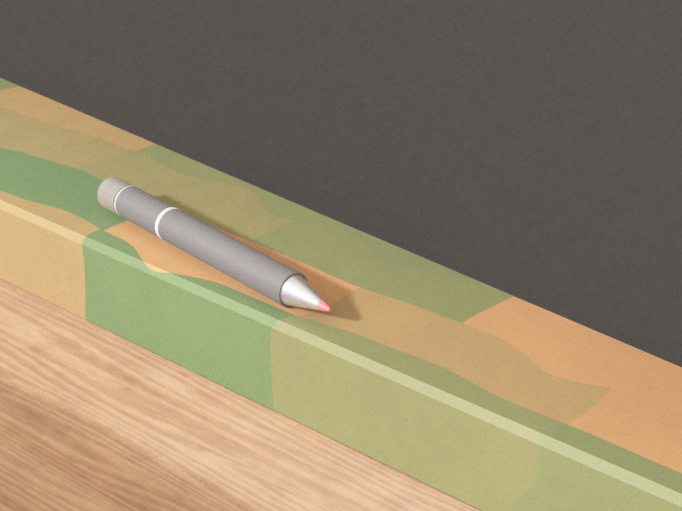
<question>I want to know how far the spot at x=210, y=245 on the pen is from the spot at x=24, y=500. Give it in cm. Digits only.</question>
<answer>143.7</answer>
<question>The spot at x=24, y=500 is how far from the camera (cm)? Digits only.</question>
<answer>180.7</answer>
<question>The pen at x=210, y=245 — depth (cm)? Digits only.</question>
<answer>44.1</answer>
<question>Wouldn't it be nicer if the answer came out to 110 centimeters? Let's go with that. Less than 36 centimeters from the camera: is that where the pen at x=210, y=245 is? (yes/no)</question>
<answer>no</answer>
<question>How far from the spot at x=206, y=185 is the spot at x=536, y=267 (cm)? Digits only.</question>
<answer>13.2</answer>
